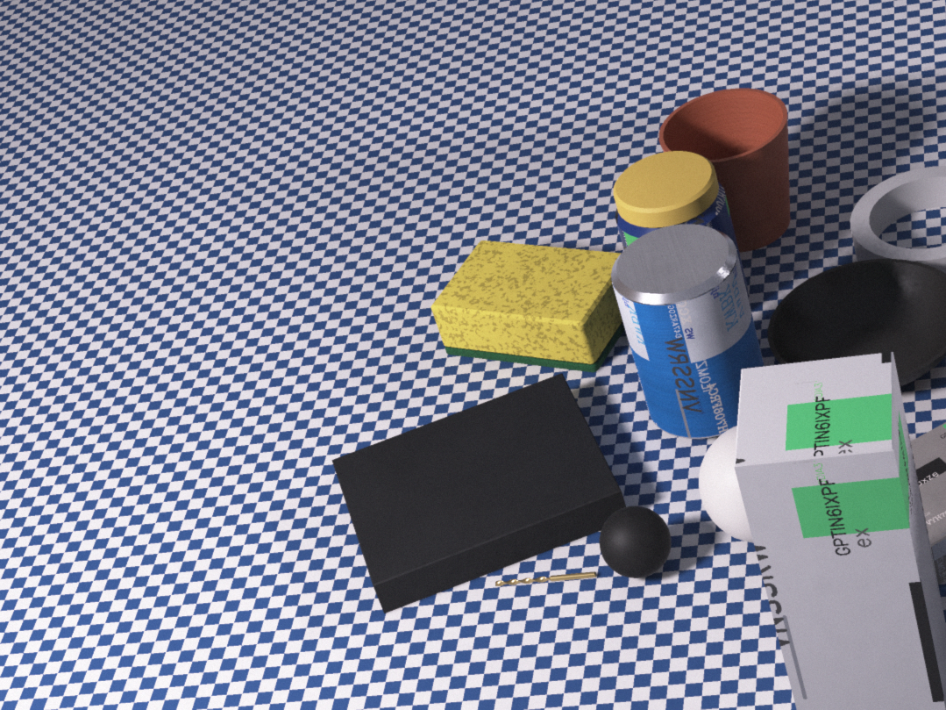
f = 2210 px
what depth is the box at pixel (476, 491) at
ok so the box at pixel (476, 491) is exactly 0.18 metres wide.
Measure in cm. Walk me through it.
Real span ≈ 18.0 cm (as stated)
Edges: (357, 537), (597, 445)
Apparent span = sqrt((597 - 357)^2 + (537 - 445)^2) = 257 px
Depth = focal length * real span / apparent span = 2210 * 18.0 / 257 = 154.8 cm
